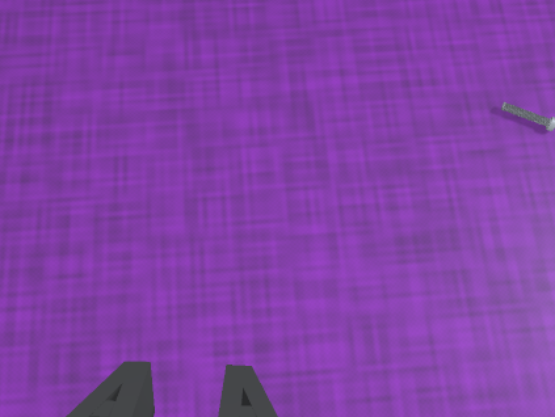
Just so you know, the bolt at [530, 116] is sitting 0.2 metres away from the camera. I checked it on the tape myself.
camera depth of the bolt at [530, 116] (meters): 0.2
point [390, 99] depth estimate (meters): 0.206
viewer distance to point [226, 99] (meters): 0.205
